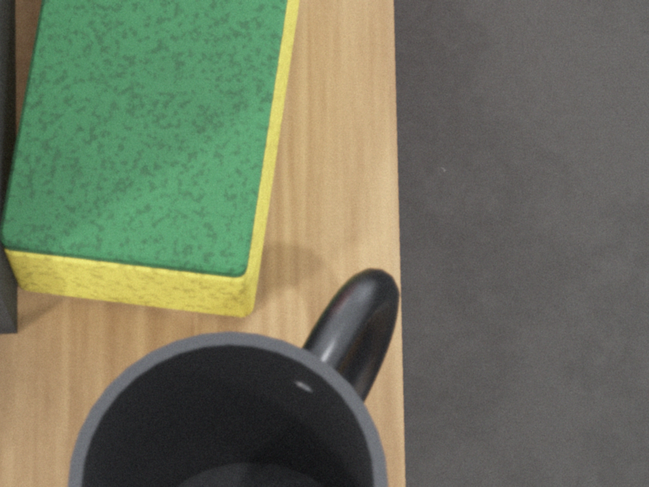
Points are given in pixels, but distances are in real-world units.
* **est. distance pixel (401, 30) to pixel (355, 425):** 1011 millimetres
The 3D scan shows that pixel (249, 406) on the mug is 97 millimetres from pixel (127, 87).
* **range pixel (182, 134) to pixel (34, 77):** 41 millimetres
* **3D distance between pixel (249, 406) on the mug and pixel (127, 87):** 97 millimetres
